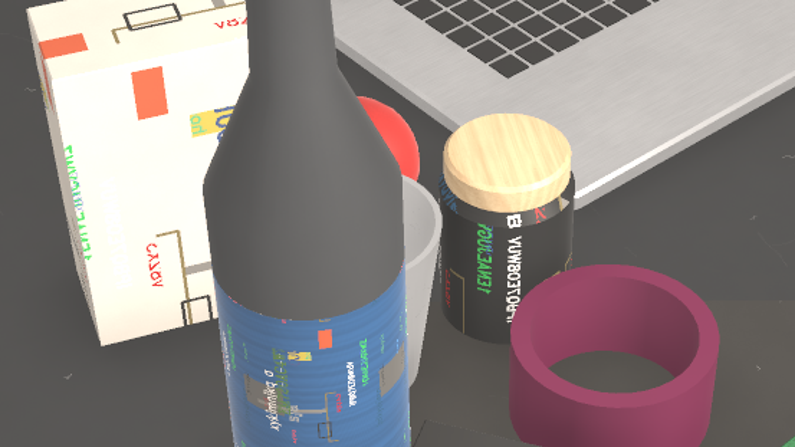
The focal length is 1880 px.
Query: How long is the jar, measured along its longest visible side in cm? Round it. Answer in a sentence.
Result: The longest visible dimension of the jar is 11 cm.
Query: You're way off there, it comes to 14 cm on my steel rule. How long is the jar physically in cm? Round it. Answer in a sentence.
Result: The longest visible dimension of the jar is 14 cm.
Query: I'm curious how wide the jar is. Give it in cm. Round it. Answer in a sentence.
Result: Width-wise, the jar comes in at 8 cm.
